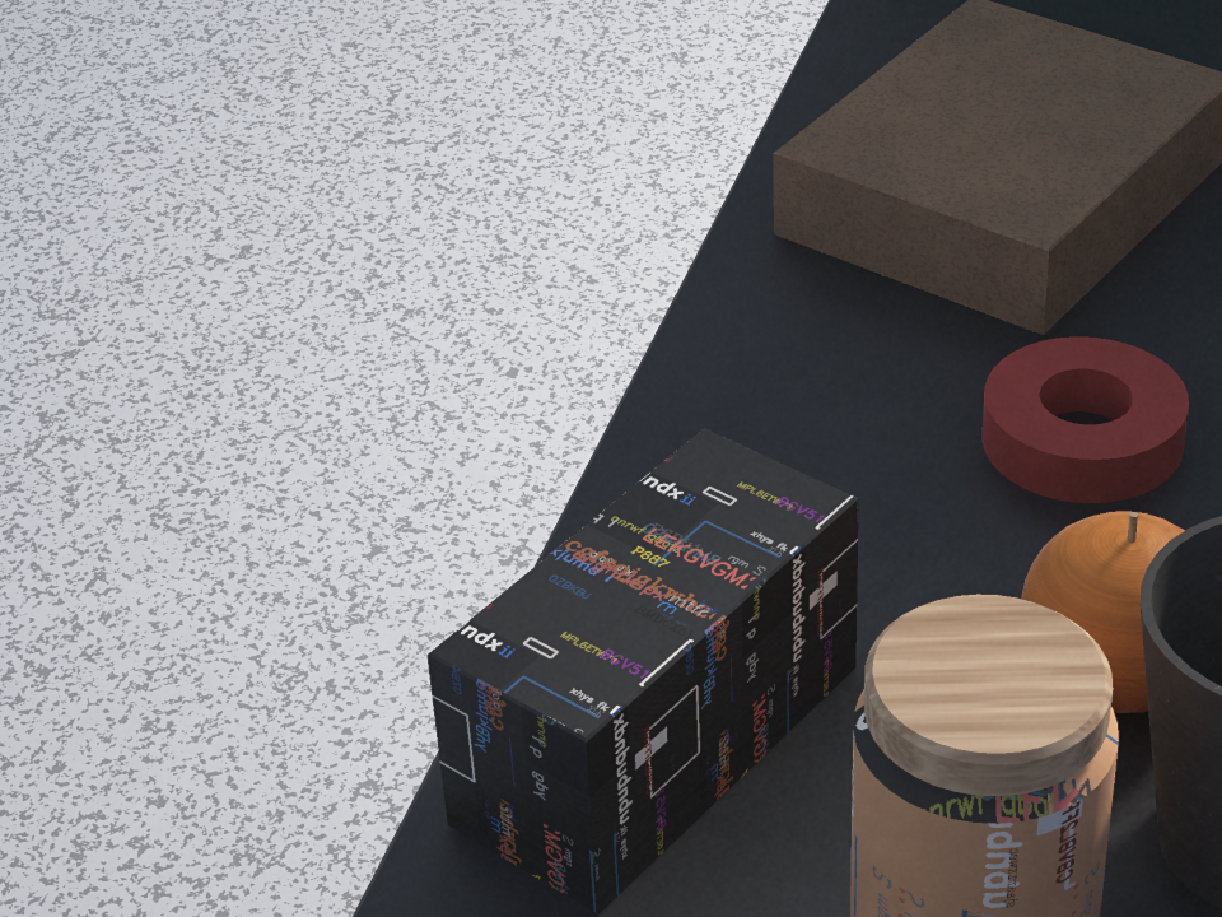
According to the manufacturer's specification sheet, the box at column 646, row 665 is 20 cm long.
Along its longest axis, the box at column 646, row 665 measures 20 cm.
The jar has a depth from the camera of 85.9 cm.
